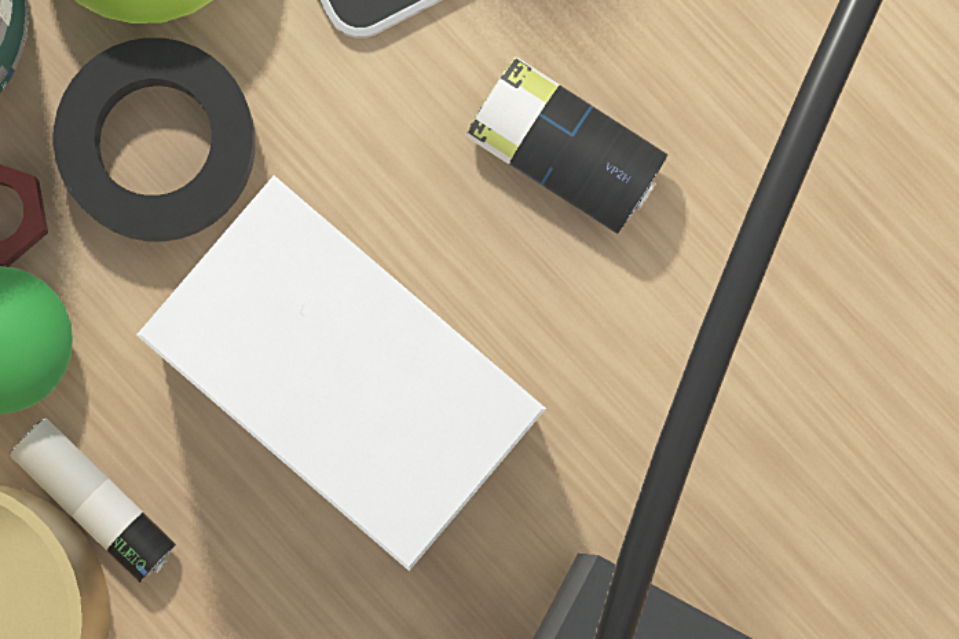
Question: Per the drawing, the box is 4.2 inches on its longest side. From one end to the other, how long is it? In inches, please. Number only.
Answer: 4.2

